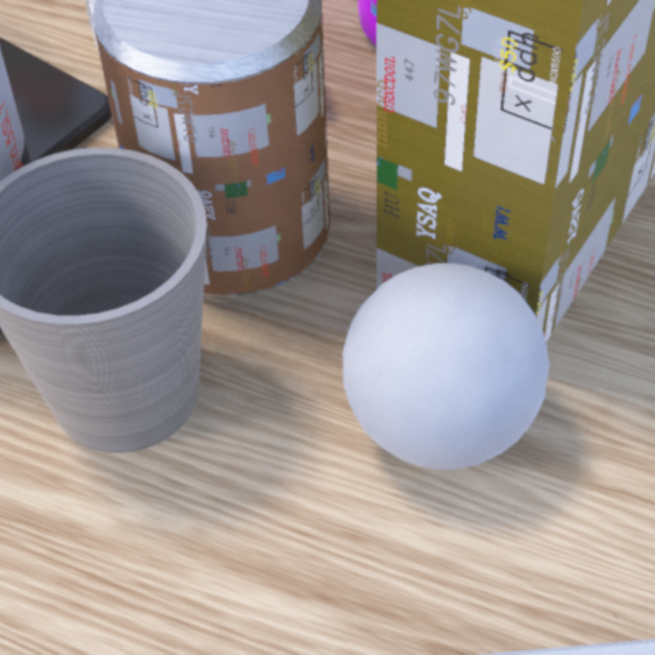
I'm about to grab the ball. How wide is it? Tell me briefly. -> 64mm wide.
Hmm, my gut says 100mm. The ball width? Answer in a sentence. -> My estimate is 64mm.
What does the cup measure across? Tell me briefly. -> Around 67mm across.
